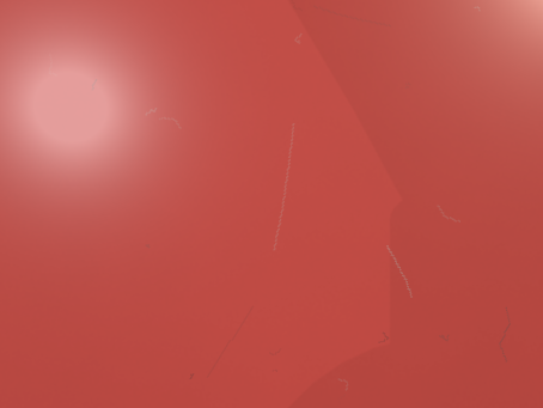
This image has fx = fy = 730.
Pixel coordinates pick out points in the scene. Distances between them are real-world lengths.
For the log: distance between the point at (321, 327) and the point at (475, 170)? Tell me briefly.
I get 47 mm.

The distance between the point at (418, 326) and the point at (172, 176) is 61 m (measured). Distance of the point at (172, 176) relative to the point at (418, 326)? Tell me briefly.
That 61 m doesn't fit this picture. I'd estimate 61 mm.

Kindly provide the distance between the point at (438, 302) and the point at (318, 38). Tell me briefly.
Roughly 61 mm in a straight line.

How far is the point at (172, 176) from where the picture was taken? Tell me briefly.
Roughly 153 mm.

